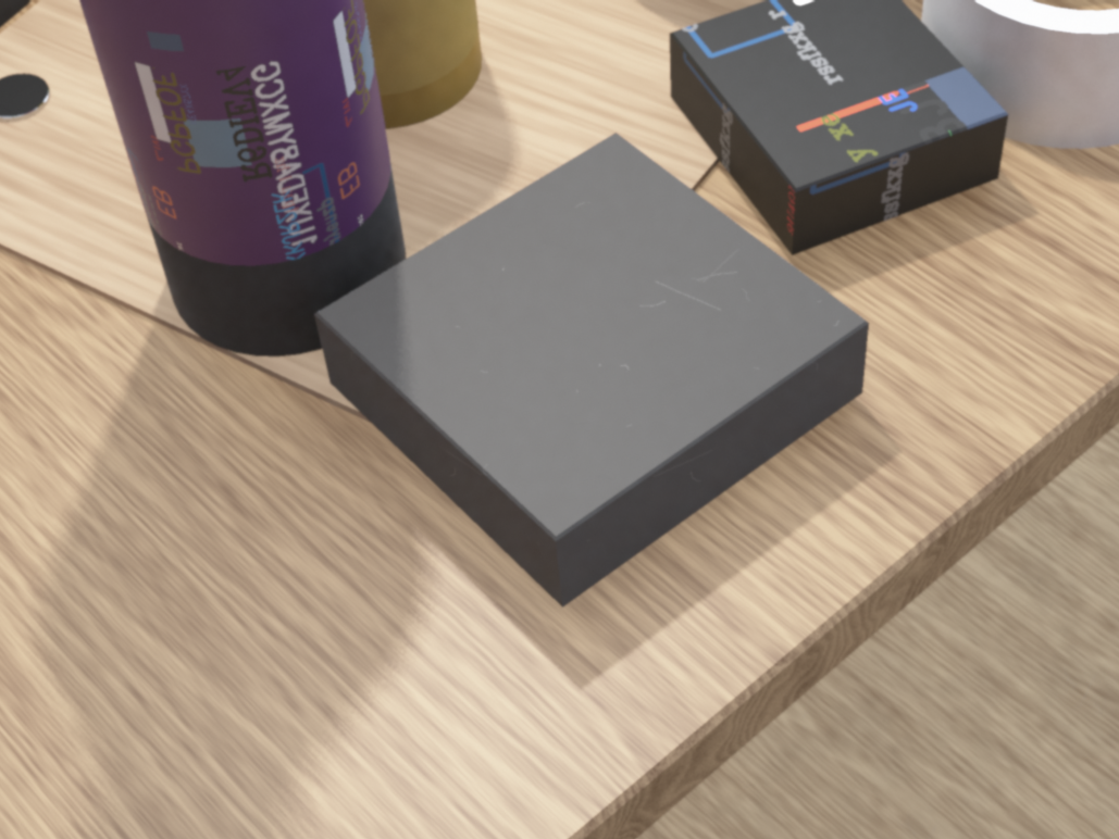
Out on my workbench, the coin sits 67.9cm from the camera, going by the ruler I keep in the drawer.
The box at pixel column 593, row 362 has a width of 12.1cm.
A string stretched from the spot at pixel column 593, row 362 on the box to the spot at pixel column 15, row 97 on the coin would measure 26.2cm.
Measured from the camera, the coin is 67.9cm away.
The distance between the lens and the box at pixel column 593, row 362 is 54.7cm.
